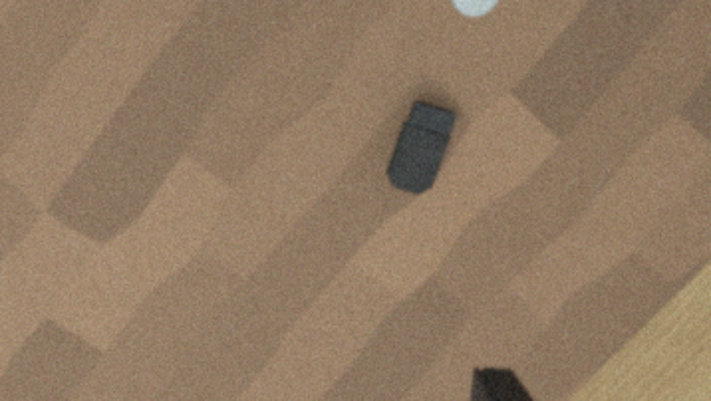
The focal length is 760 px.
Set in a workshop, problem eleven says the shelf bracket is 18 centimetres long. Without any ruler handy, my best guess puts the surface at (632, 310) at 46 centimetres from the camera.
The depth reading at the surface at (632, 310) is 47.1 centimetres.
